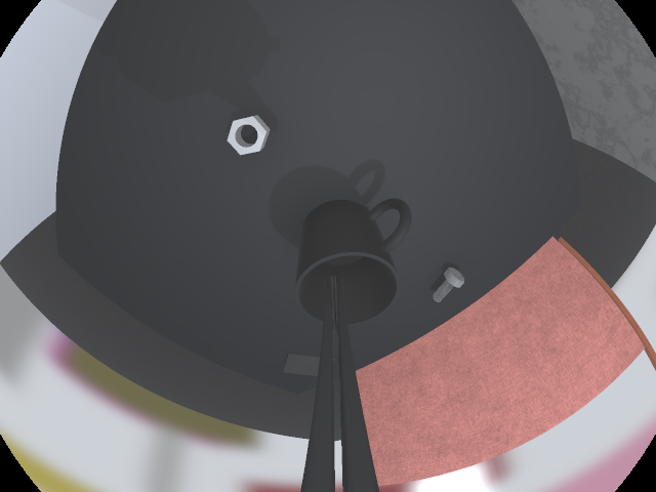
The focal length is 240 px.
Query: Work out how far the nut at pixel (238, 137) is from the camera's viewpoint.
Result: 18.6 centimeters.
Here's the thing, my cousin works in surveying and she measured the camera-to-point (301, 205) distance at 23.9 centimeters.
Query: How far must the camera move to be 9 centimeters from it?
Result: 14.9 centimeters.
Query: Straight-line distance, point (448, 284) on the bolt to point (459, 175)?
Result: 14.7 centimeters.
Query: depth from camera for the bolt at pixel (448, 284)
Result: 29 centimeters.
